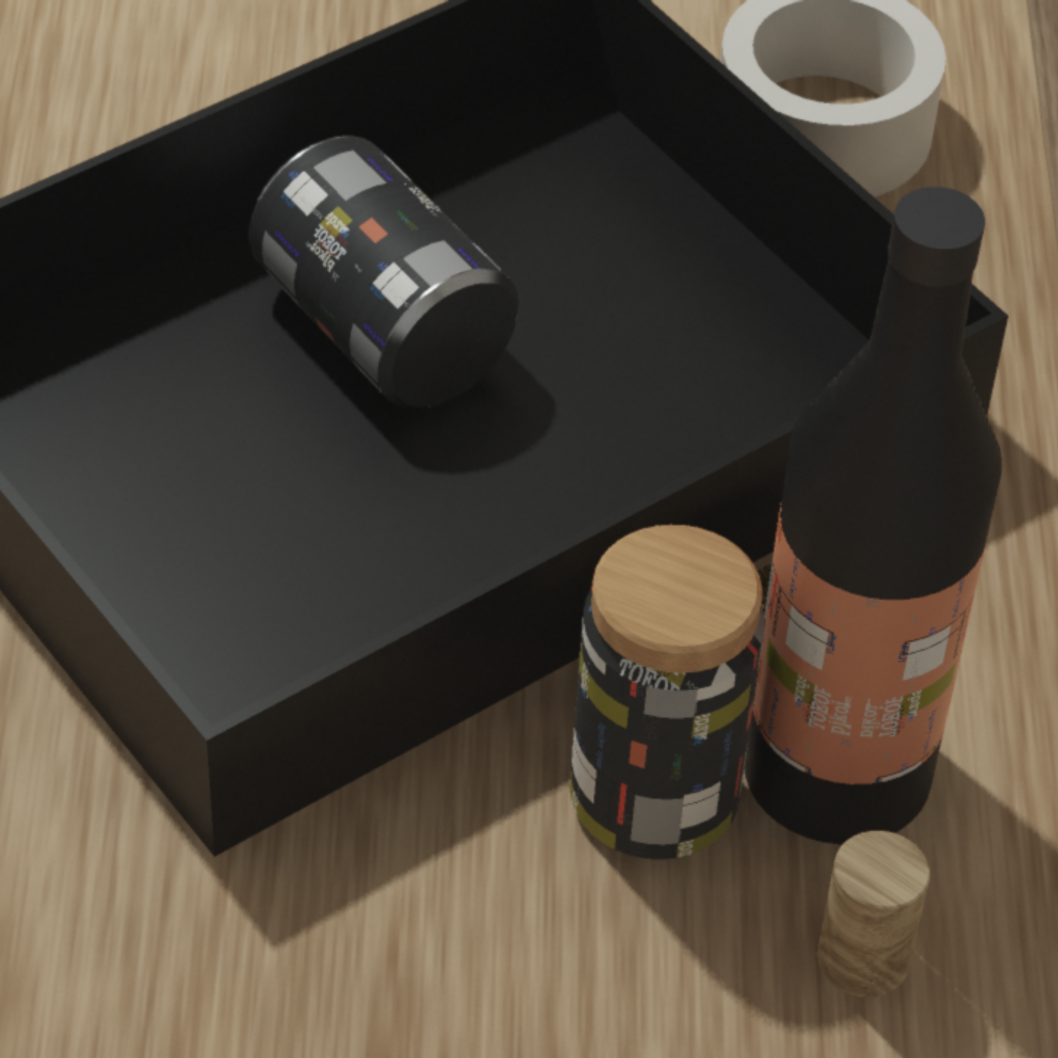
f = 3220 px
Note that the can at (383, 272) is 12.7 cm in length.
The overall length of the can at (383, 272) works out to 12.7 cm.
